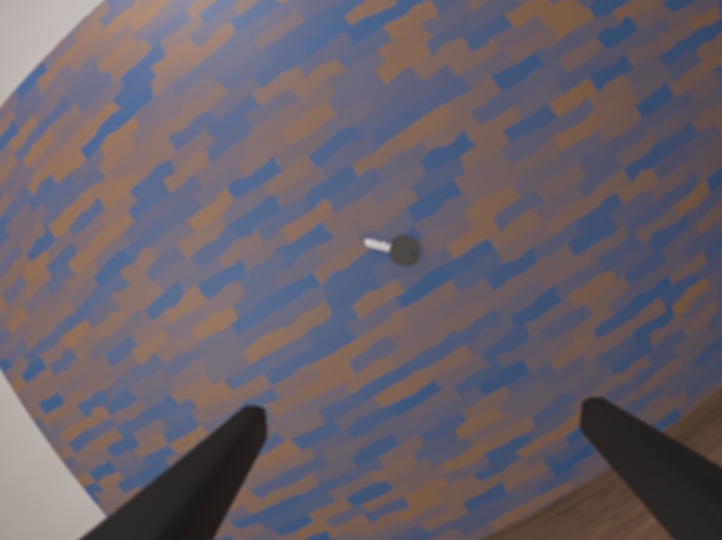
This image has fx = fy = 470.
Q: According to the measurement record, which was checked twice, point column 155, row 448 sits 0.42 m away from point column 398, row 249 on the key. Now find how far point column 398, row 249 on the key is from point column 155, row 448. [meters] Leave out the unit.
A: 0.42
